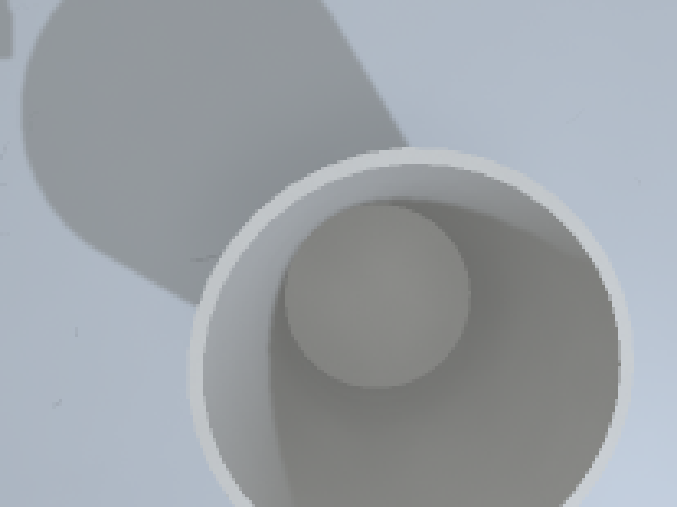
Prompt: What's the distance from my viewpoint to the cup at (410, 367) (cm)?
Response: 27.1 cm

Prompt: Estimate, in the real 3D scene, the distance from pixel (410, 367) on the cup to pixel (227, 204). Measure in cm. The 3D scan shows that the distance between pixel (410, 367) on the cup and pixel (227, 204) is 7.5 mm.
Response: About 7.5 cm, going by the photo. Is 7.5 mm a typo?

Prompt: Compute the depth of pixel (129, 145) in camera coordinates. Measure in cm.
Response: 26.5 cm

